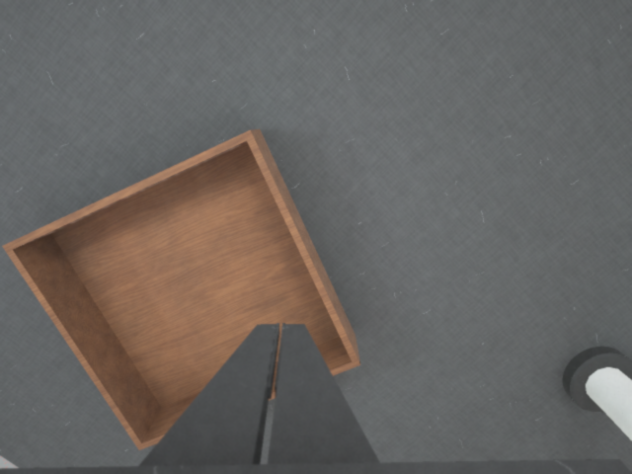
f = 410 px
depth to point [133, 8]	0.443m
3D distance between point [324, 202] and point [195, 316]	0.223m
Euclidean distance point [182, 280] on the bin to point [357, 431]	0.471m
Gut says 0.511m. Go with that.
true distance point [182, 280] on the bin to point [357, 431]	0.471m
